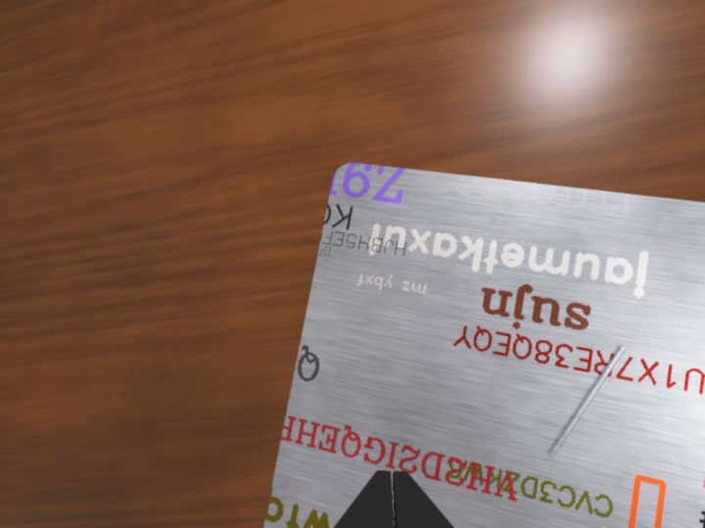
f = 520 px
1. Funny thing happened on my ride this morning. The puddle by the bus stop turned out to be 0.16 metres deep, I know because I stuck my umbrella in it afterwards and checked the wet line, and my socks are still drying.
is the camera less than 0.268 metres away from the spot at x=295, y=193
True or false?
false
